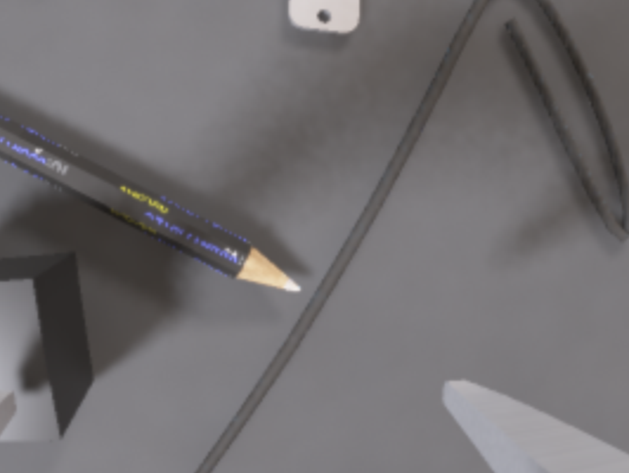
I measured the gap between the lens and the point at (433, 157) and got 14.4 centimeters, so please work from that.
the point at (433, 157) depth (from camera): 14.4 centimeters
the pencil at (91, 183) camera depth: 12.2 centimeters
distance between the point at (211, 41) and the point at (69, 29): 3.6 centimeters
